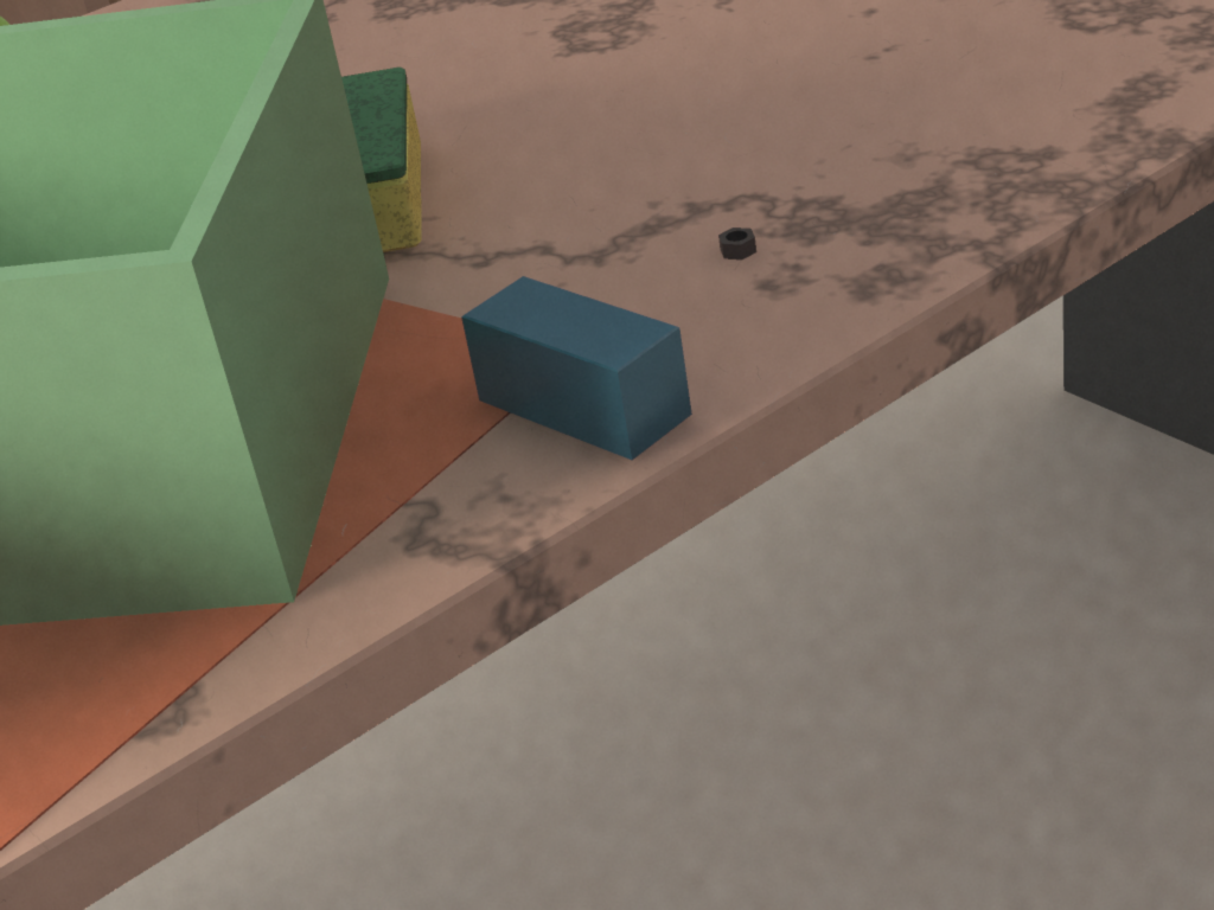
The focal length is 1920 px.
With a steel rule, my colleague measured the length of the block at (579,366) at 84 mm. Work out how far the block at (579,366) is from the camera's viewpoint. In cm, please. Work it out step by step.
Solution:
Physical size = 8.4 cm (given)
Edges: (463, 329), (690, 405)
Size in pixels = √((690 - 463)² + (405 - 329)²) = 239 px
Distance from the camera = focal length · physical size / size in pixels = 1920 · 8.4 / 239 = 67.5 cm
